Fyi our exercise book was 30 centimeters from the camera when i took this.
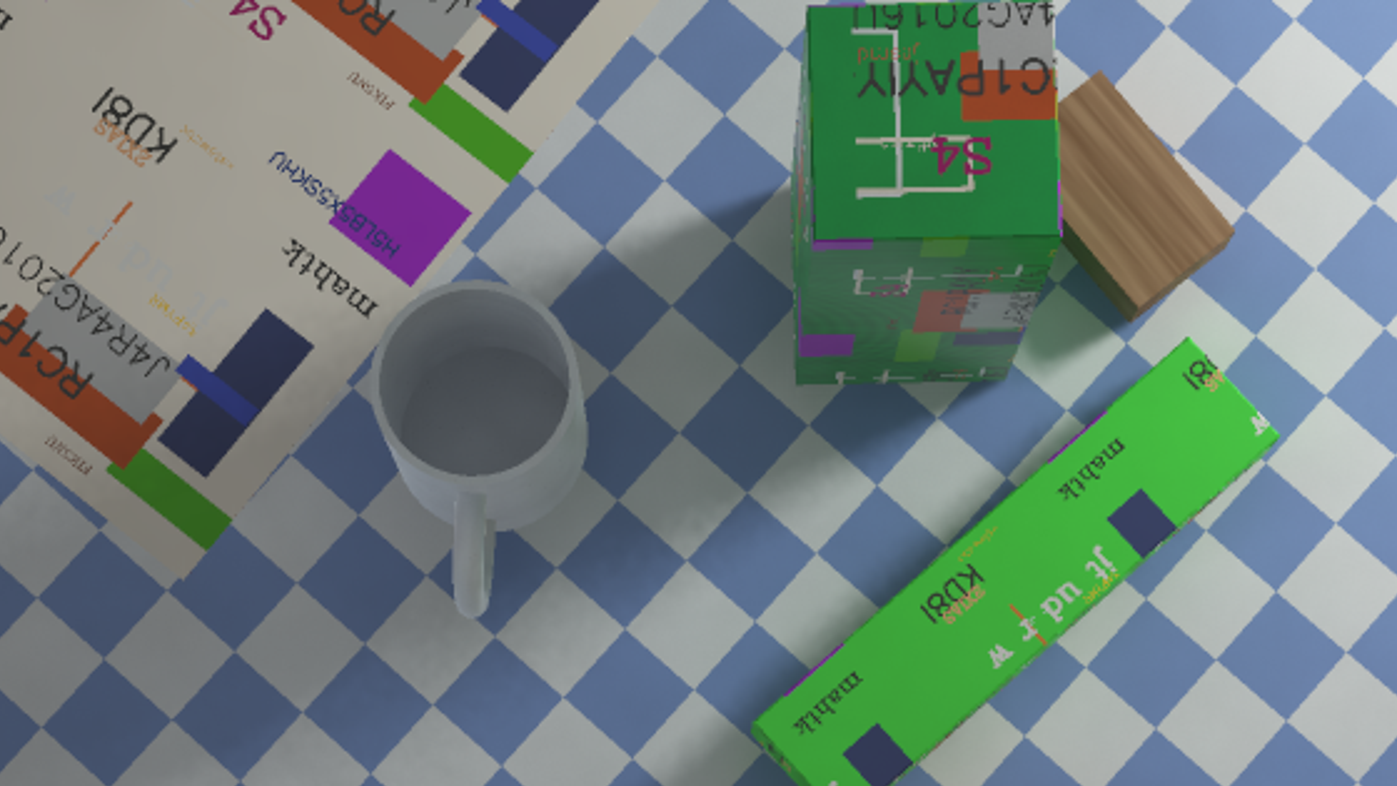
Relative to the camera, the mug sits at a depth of 133 centimeters.
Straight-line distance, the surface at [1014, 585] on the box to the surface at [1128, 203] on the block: 14 centimeters.
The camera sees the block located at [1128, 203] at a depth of 132 centimeters.
